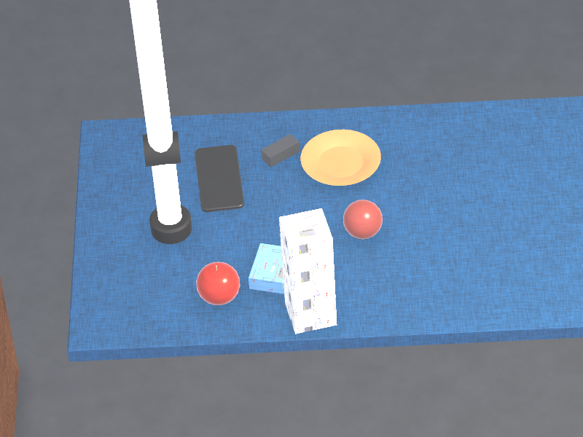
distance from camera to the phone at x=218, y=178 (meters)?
~4.05 metres

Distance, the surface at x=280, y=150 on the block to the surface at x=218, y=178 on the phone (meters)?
~0.12 metres

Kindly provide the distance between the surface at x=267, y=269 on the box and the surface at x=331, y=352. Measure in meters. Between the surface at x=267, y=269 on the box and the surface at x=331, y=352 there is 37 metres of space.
37 metres can't be right. It looks like about 0.85 metres.

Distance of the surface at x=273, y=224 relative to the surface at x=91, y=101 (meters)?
~1.36 metres

